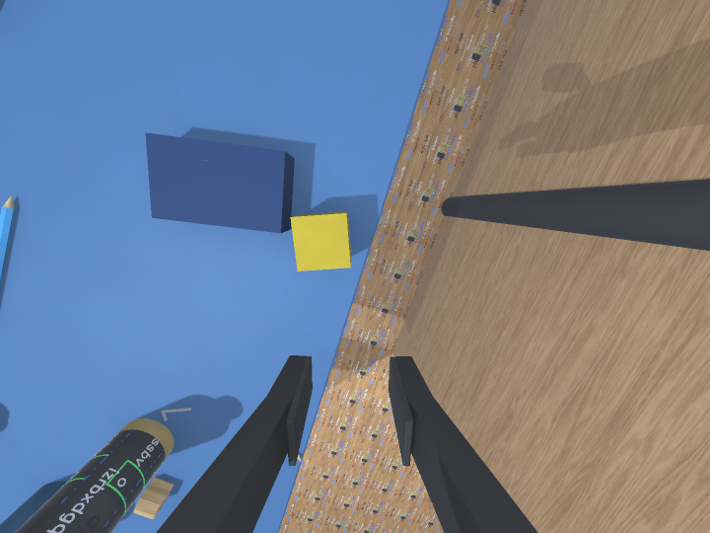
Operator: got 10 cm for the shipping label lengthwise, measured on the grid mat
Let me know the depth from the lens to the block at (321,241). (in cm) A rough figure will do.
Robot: 20 cm
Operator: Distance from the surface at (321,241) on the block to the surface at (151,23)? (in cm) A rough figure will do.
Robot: 22 cm
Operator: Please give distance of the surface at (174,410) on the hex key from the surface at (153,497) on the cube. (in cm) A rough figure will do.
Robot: 11 cm
